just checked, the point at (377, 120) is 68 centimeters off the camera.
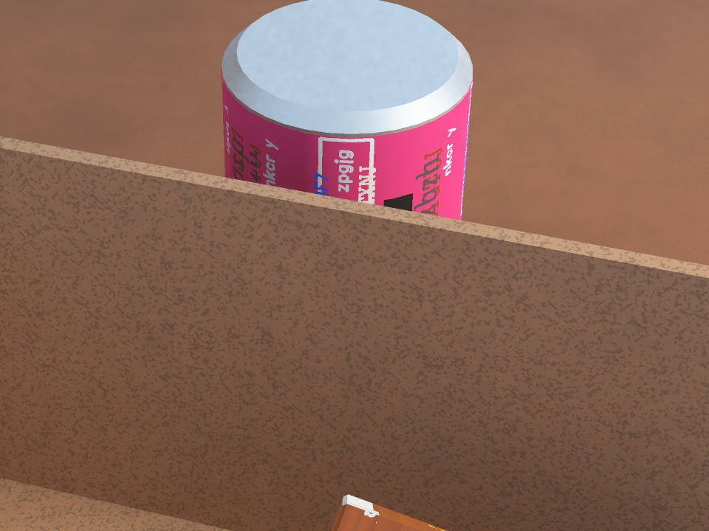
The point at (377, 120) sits 68 centimeters from the camera.
